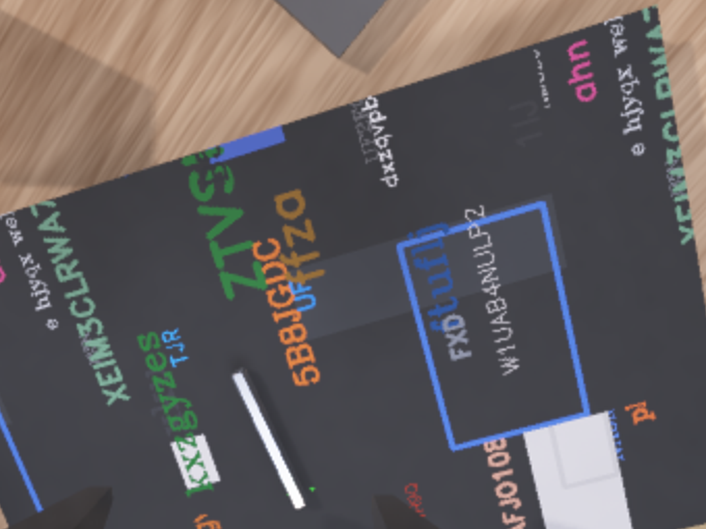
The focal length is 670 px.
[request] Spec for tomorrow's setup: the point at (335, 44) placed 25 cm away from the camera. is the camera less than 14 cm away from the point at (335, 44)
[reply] Nope.
